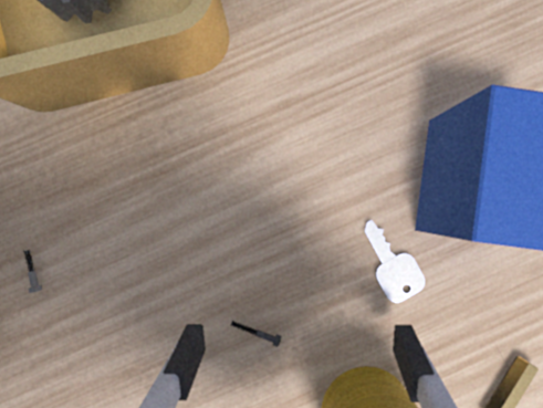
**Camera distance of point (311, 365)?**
16.6 centimetres.

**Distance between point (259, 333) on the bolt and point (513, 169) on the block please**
11.6 centimetres.

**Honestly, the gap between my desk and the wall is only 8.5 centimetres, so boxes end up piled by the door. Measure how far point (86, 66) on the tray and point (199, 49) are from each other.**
4 centimetres.

